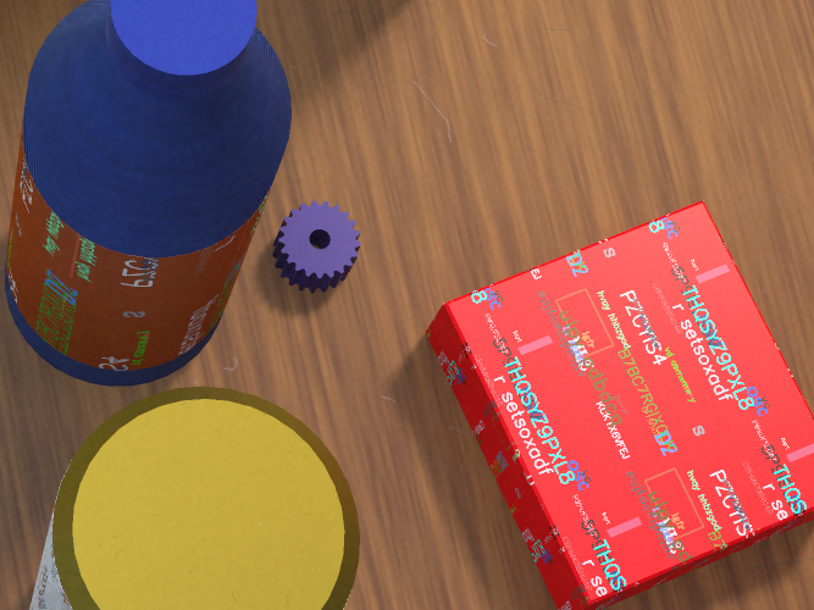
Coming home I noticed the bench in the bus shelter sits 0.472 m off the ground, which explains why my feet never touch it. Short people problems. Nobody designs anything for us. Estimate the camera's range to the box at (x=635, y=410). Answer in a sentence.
The distance from the camera to the box at (x=635, y=410) is 0.677 m.

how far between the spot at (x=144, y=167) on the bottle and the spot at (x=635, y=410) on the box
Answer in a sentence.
Going straight from the spot at (x=144, y=167) on the bottle to the spot at (x=635, y=410) on the box covers 0.176 m.

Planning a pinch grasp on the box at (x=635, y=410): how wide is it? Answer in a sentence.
Measured across, the box at (x=635, y=410) comes to 0.08 m.

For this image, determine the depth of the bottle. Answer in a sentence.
The bottle sits 0.569 m from the camera.

